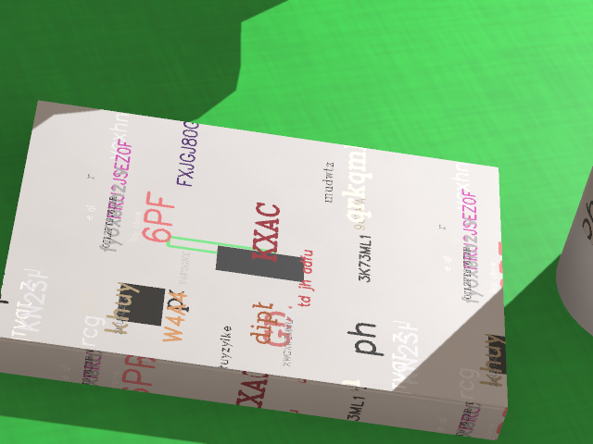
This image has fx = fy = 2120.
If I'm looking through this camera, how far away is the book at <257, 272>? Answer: 33.3 inches.
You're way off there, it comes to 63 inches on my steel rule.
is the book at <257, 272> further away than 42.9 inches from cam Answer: Yes.
